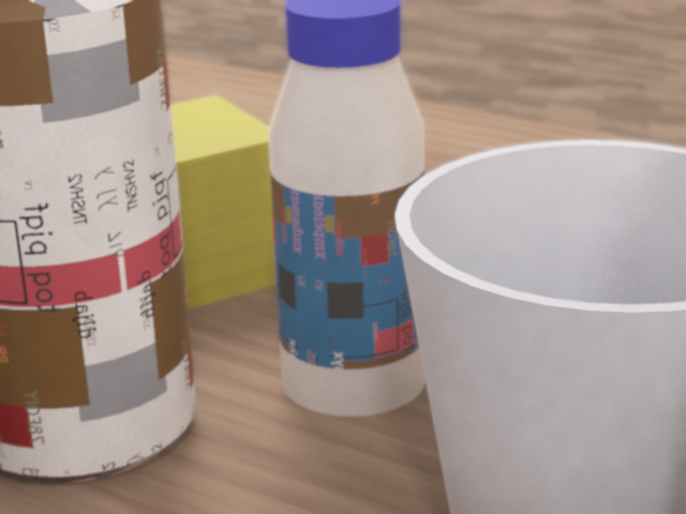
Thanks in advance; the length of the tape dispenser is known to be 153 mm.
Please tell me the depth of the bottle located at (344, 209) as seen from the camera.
369 mm
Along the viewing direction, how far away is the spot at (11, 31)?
312 mm
